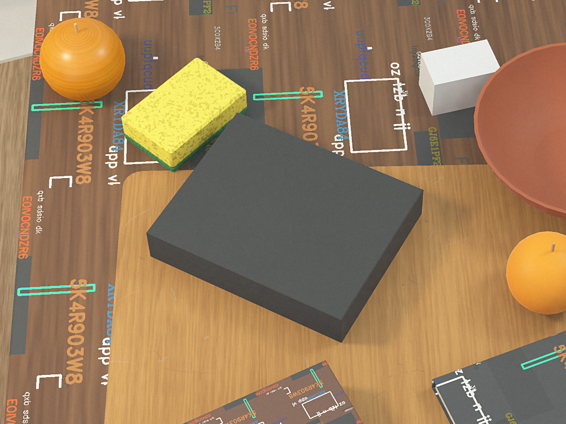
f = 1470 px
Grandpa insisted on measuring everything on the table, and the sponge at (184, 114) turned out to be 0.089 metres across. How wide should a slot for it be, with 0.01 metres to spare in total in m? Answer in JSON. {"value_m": 0.099}
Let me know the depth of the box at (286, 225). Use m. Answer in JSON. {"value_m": 1.603}
